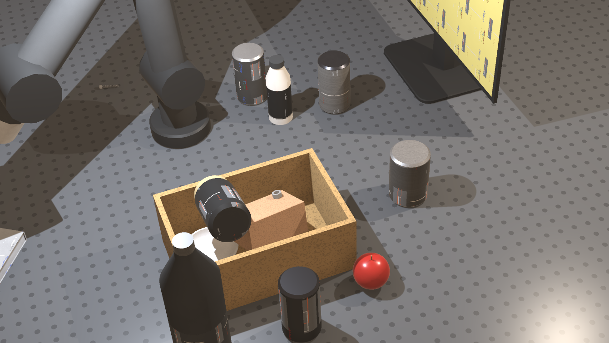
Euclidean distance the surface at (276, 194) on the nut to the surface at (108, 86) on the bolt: 0.59 m
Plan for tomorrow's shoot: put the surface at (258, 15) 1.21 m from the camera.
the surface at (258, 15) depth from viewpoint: 2.2 m
